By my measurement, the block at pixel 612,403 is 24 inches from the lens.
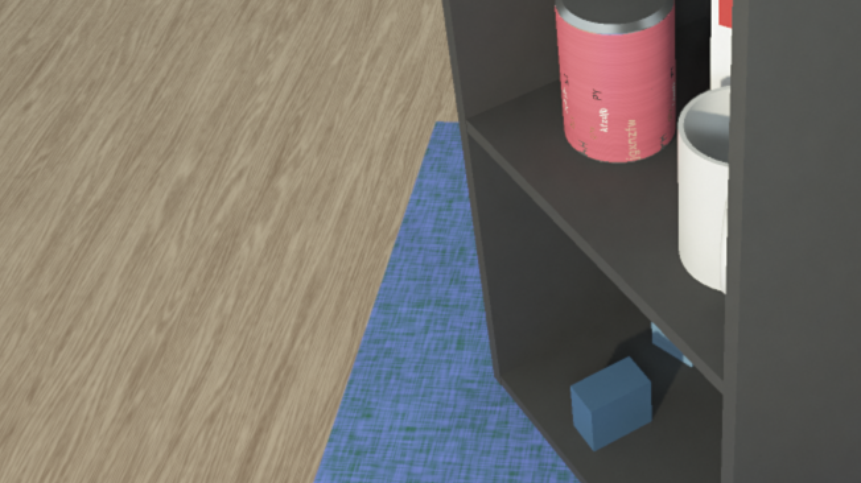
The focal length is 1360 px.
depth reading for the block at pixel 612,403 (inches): 24
